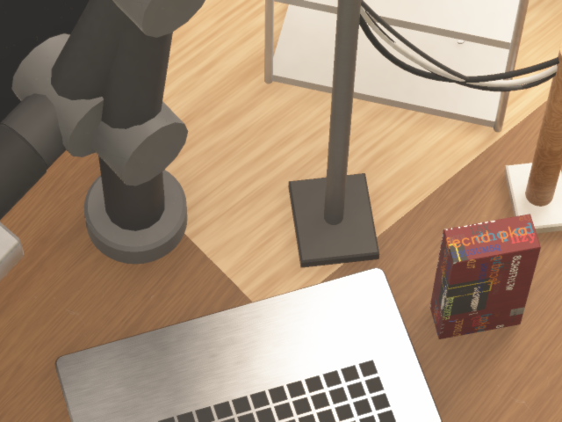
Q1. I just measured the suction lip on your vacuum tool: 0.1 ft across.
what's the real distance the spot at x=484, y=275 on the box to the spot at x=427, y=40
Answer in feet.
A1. around 1.2 ft

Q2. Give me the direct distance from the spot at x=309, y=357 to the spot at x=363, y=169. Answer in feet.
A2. around 0.8 ft

